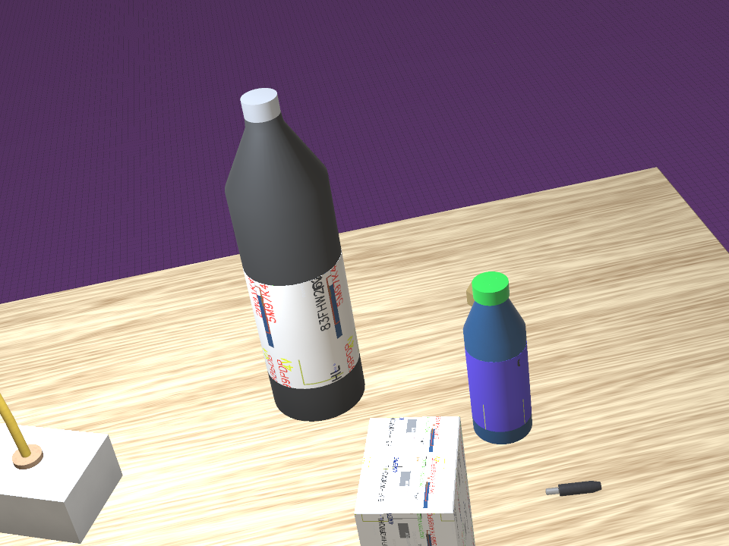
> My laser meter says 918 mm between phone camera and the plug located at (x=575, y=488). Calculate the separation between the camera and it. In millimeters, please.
918 millimeters
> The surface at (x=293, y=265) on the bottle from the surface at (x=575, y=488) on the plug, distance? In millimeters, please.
roughly 295 millimeters
